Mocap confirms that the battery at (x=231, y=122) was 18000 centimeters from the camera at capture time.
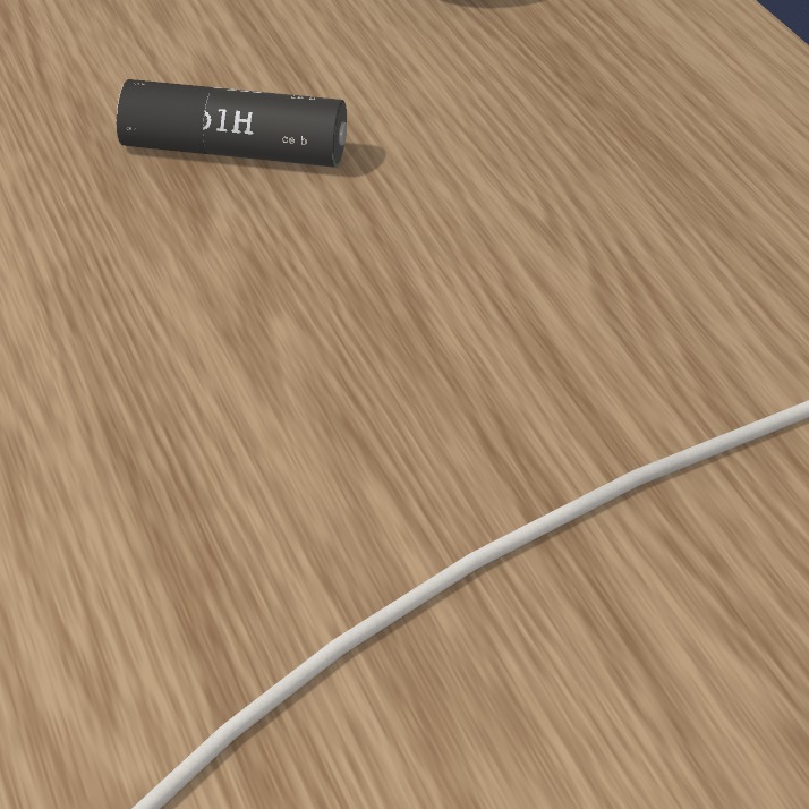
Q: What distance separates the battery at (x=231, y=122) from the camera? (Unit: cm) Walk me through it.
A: 18000 centimeters can't be right, so I'll go by the picture.
Real size: about 2.0 cm
Edge pixels: (228, 155), (234, 90)
Size in pixels = sqrt((234 - 228)^2 + (155 - 90)^2) = 65 px
Focal length: about 2150 px
Depth = focal length * real size / size in pixels = 2150 * 2.0 / 65 = 66.2 cm
